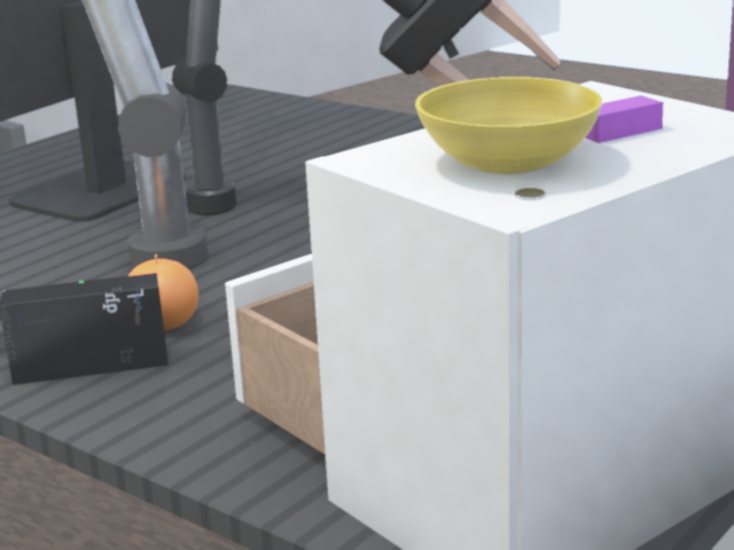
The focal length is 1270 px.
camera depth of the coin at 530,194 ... 87 cm
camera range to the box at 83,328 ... 129.9 cm
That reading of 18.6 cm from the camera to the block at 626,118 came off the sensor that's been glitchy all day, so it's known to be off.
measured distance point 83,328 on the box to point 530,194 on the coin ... 59.9 cm
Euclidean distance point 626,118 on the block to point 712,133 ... 6.9 cm
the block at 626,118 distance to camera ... 98.1 cm
